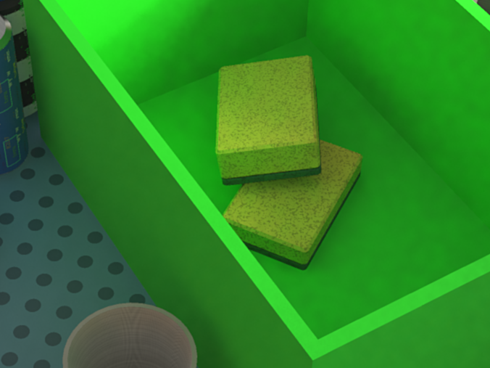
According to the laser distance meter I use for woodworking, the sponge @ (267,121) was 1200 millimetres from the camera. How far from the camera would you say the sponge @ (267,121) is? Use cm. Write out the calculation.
Depth ≈ 120.0 cm (from the question)
There's nothing to calculate: the depth is 120.0 cm.
